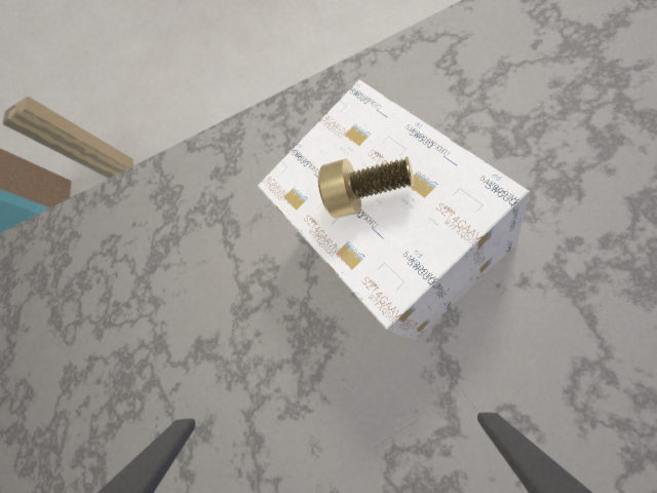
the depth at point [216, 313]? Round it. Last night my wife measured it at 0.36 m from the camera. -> The range from the camera to point [216, 313] is 0.36 m.
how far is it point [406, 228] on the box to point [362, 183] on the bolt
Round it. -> The distance from point [406, 228] on the box to point [362, 183] on the bolt is 0.04 m.
